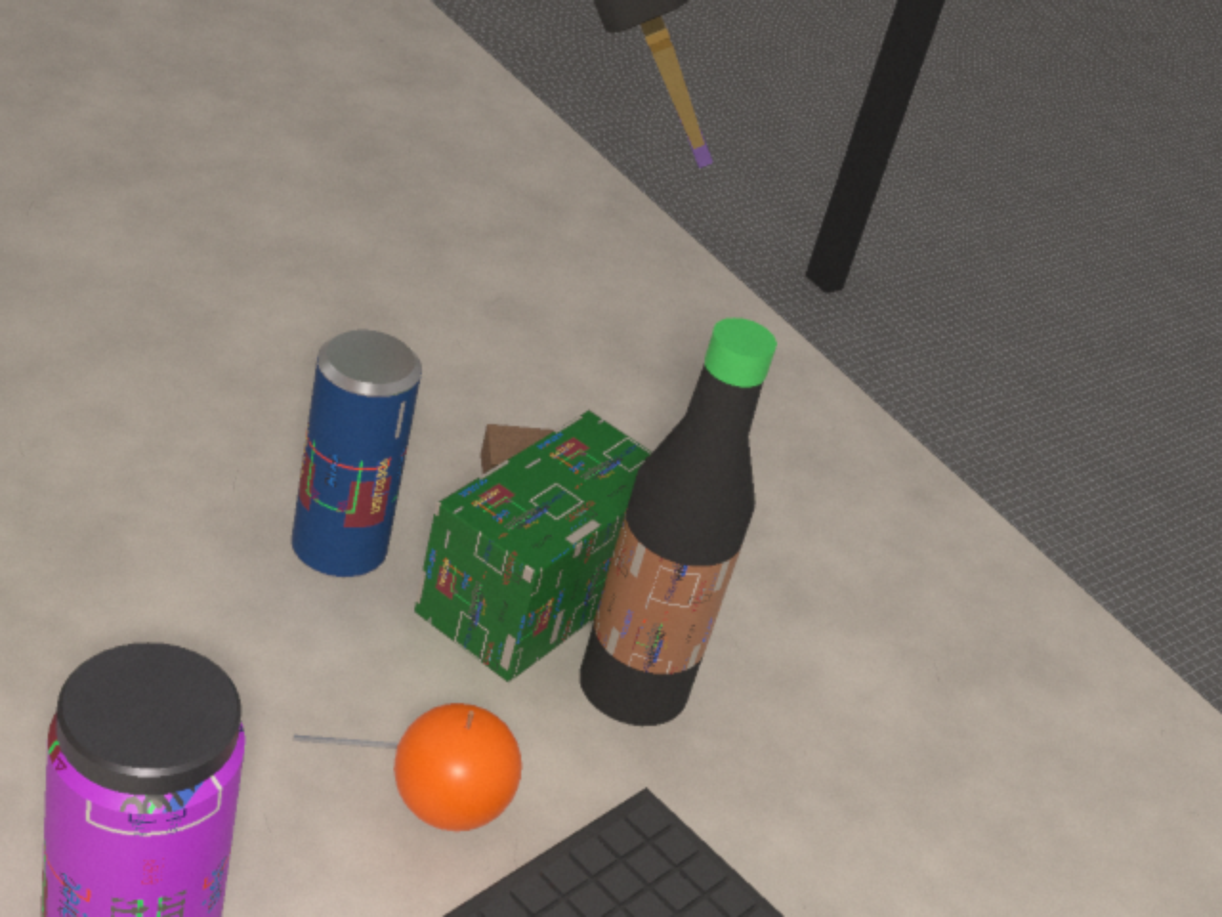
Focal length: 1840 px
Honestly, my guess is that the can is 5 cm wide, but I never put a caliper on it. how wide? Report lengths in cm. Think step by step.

Depth: about 95.1 cm
Opposite edges: (305, 445), (403, 463)
Apparent size = sqrt((403 - 305)^2 + (463 - 445)^2) = 100 px
Physical size = depth * apparent size / focal length = 95.1 * 100 / 1840 = 5.2 cm
